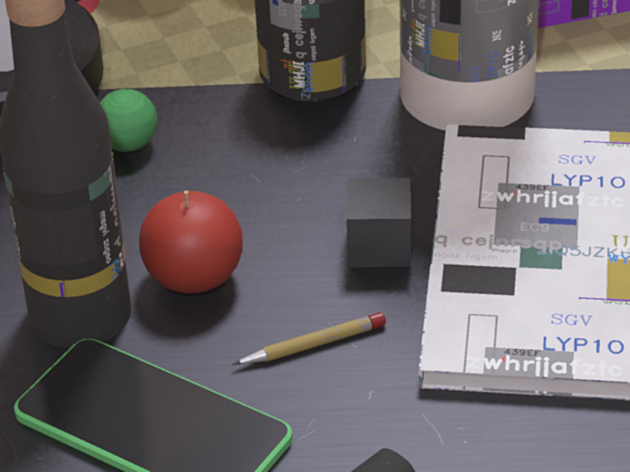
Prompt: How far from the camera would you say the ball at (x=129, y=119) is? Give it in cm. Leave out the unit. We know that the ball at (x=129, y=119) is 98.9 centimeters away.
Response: 98.9

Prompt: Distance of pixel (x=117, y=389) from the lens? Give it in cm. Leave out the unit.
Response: 87.8

